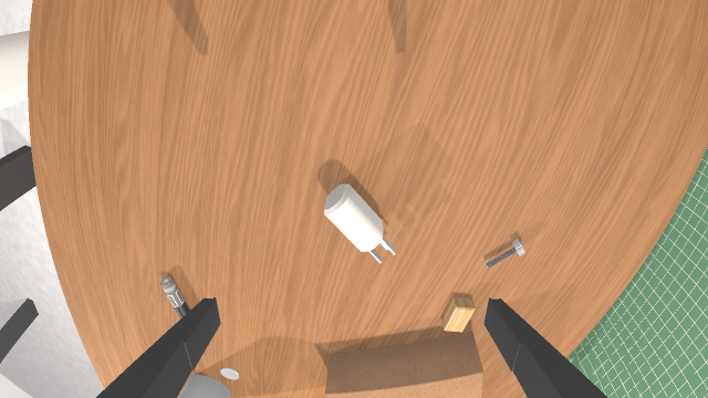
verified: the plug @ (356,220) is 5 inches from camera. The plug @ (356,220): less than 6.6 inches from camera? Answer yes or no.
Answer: Yes.
